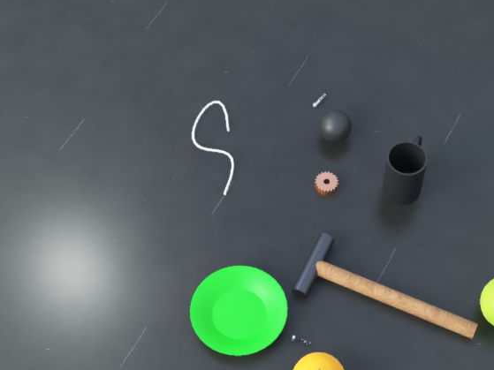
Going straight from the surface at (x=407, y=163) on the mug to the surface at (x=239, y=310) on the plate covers 1.2 feet.
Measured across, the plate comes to 0.5 feet.
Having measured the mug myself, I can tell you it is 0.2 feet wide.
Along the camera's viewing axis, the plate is 5 feet out.
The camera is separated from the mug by 5.3 feet.
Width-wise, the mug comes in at 0.2 feet.
